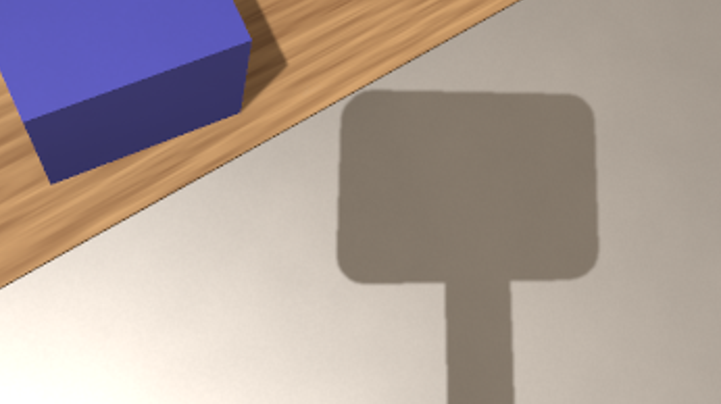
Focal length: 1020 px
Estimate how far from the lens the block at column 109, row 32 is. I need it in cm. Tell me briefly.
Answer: That's 19 cm.
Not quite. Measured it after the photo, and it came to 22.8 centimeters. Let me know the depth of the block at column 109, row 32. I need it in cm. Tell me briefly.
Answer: 22.8 cm from the camera.
